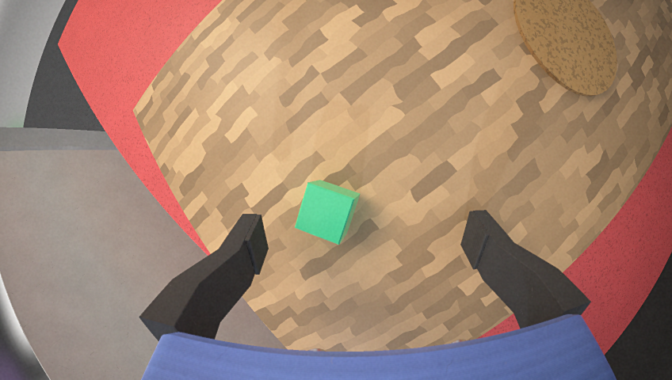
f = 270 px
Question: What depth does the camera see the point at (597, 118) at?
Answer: Looks like 0.108 m.

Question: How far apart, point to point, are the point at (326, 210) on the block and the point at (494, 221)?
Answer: Somewhere around 0.081 m.

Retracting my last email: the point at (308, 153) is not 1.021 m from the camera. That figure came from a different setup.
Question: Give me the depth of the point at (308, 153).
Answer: The point at (308, 153) sits about 0.15 m away.

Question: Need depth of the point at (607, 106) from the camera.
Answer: That's 0.105 m.

